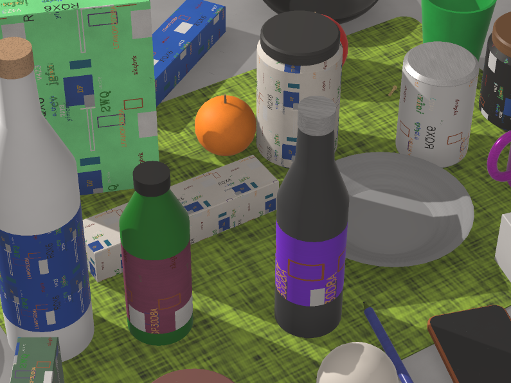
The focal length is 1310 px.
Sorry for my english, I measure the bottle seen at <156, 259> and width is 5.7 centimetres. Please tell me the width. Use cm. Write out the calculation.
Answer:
True size ≈ 5.7 cm (given)
No estimate is needed, so the answer is 5.7 cm.
